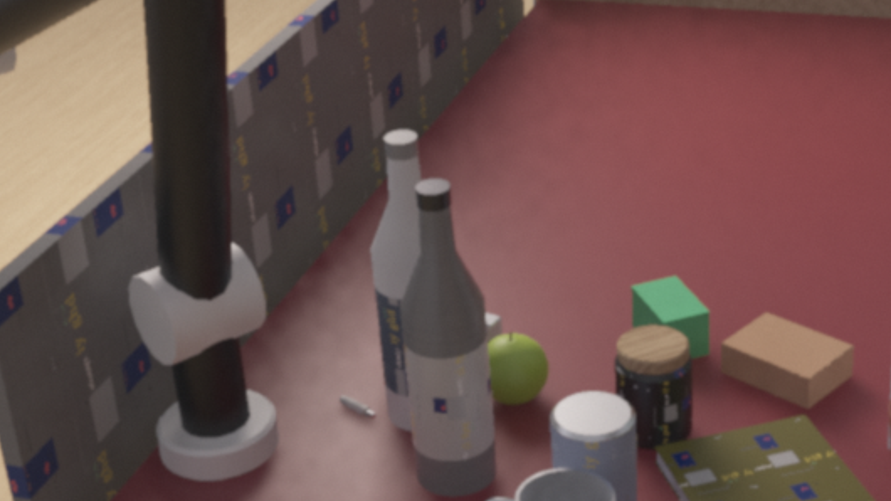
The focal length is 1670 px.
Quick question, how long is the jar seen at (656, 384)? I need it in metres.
Approximately 0.12m

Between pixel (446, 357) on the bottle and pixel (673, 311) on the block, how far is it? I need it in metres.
Approximately 0.33m

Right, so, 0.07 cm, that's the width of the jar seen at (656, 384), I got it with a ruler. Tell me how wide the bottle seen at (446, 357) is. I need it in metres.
Approximately 0.07m

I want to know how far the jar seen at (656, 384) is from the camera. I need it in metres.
Approximately 1.55m

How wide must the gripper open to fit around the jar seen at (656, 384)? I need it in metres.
0.07 cm can't be right. It looks like about 0.07m.

